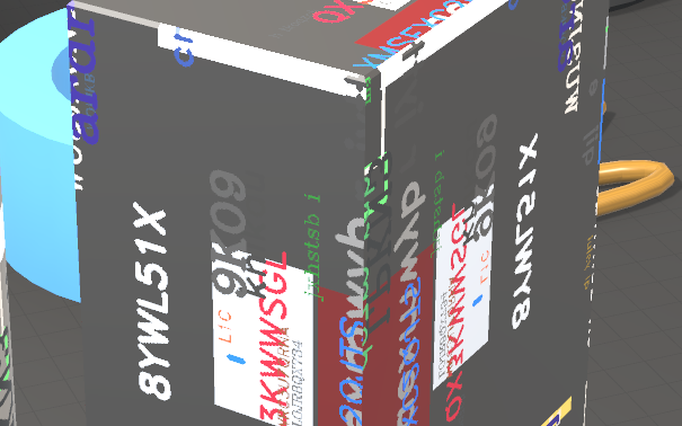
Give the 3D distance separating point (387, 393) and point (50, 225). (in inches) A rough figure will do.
roughly 10 in
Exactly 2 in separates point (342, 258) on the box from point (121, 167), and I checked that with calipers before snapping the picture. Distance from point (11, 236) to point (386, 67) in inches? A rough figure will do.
roughly 12 in
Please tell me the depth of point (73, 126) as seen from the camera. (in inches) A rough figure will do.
roughly 20 in
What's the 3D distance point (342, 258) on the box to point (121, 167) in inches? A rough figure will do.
2 in
